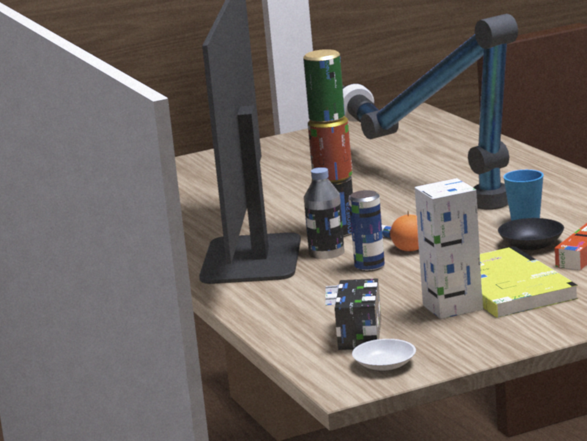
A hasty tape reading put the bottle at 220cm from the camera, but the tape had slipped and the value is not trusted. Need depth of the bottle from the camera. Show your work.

Real span ≈ 6.4 cm
Endpoints: (305, 215), (341, 211)
Span in pixels = √((341 − 305)² + (215 − 211)²) = 36 px
Focal length ≈ 1620 px
Distance from the camera = focal length × real span ÷ span in pixels = 1620 × 6.4 ÷ 36 = 288.0 cm
